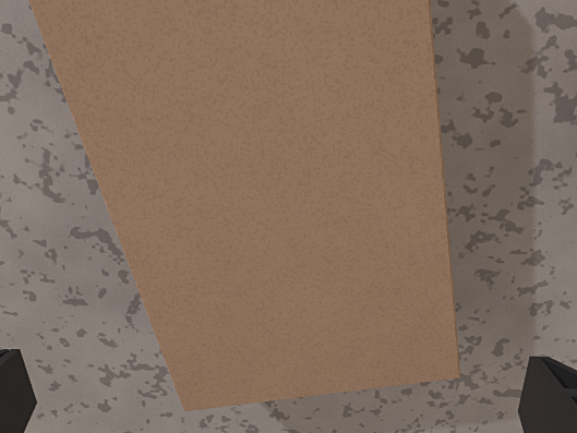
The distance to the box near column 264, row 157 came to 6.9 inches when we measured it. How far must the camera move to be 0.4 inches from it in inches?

It works out to 6.5 inches.

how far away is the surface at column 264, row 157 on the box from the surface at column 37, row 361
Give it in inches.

I get 6.9 inches.

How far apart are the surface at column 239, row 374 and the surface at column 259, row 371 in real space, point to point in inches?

Straight line: 0.3 inches.

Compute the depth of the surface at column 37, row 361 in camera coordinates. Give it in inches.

The camera is 10.7 inches from the surface at column 37, row 361.

